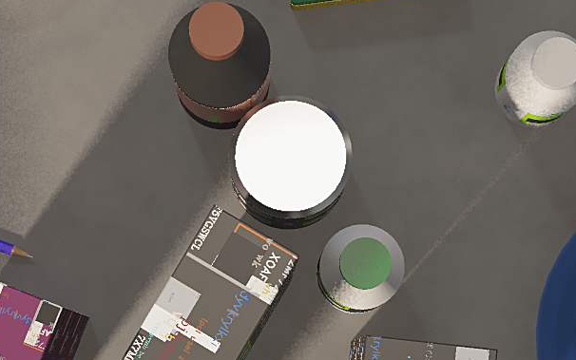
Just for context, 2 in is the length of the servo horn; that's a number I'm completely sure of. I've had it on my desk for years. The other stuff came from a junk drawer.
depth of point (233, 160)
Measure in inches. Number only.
54
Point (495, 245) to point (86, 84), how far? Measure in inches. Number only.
11
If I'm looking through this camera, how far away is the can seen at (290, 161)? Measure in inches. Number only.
54
